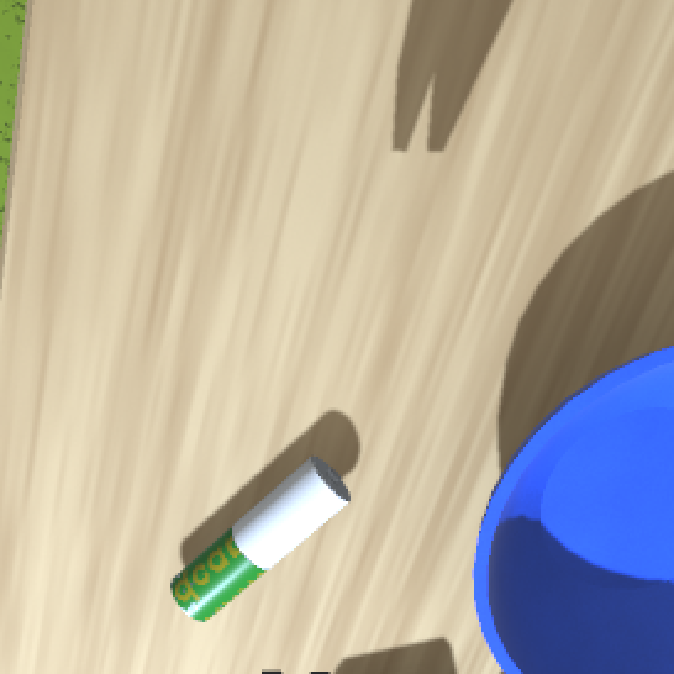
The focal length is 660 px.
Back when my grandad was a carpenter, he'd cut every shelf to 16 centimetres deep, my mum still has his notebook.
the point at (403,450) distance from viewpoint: 16.4 centimetres
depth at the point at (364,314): 15.6 centimetres
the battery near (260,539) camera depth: 15.1 centimetres
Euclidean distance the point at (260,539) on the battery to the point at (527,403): 7.3 centimetres
